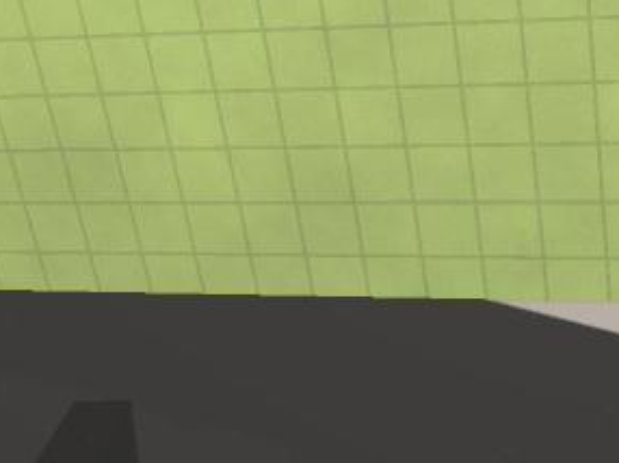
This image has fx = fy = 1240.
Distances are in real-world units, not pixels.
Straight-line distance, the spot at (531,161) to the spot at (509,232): 1 inch.
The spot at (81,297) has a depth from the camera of 48 inches.
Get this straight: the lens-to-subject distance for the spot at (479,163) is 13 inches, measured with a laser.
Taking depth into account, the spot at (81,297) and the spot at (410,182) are 37 inches apart.
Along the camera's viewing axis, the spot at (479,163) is 13 inches out.
